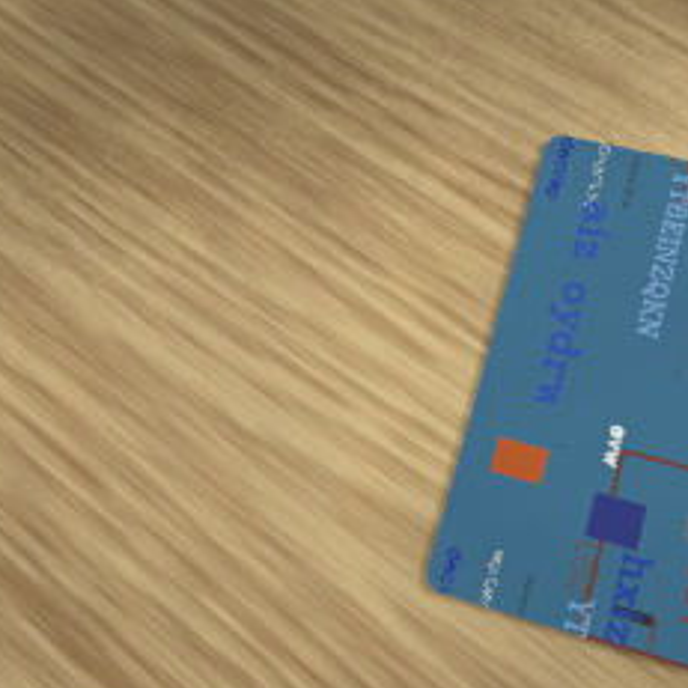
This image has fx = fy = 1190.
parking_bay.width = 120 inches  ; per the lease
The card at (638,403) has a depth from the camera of 8.1 inches.
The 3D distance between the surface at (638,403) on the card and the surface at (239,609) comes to 3.1 inches.
